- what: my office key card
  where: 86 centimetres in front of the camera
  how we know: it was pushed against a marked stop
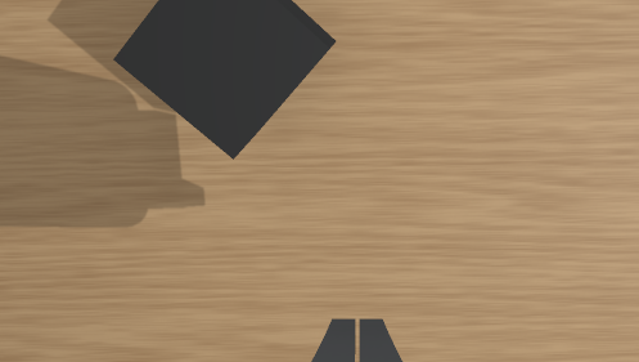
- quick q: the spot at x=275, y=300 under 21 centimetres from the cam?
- Yes
